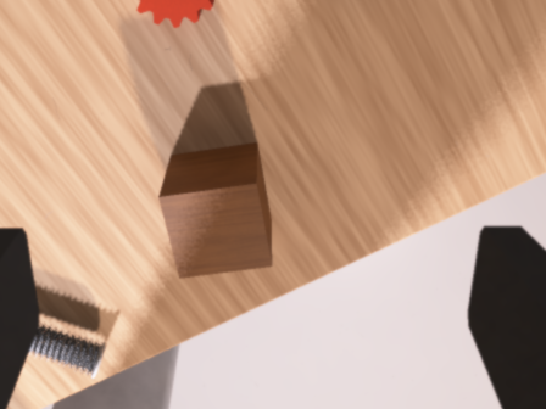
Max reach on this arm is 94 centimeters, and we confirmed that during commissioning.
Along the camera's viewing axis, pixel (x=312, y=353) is 150 centimeters out.
